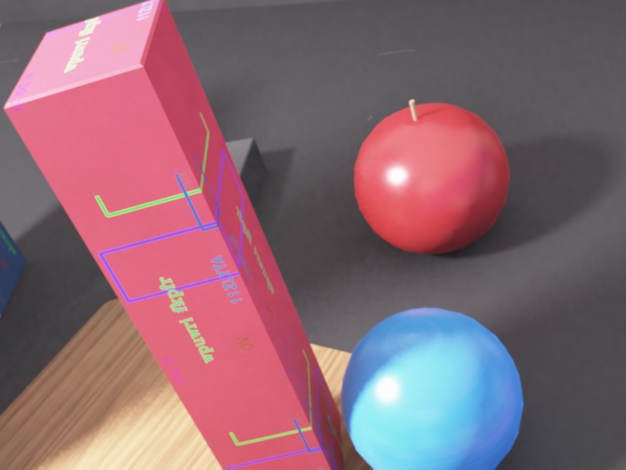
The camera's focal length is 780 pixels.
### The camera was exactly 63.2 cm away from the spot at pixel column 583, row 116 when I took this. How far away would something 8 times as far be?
505.6 cm

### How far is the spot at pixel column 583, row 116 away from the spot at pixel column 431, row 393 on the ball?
36.4 cm

